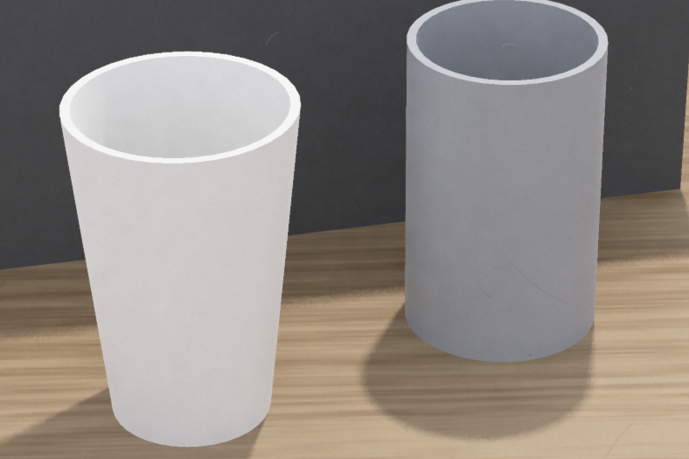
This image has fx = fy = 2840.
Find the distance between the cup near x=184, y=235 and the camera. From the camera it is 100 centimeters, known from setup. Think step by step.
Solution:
Depth ≈ 100.0 cm (given)
There's nothing to calculate: the depth is 100.0 cm.
